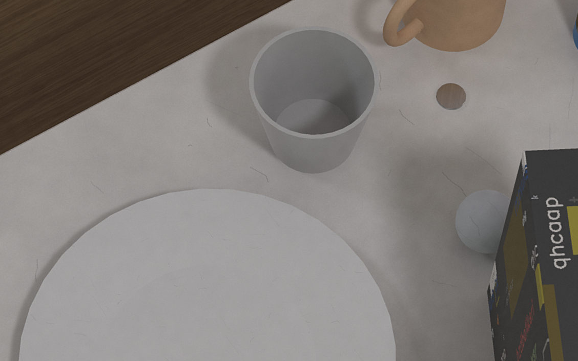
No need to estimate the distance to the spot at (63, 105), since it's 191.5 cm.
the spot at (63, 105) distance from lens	191.5 cm.
